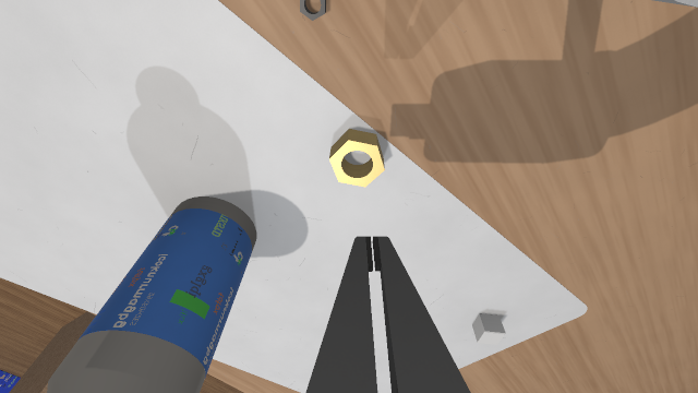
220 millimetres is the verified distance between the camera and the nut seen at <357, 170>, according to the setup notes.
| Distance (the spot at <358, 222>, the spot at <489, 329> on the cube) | 174 millimetres |
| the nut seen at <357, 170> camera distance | 220 millimetres |
